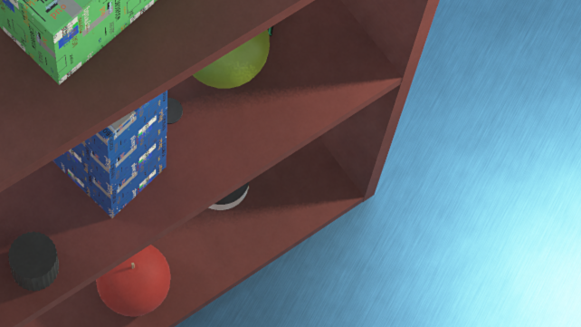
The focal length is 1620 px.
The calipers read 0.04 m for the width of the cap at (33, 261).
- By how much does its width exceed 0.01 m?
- 0.03 m
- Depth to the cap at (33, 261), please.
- 1.33 m
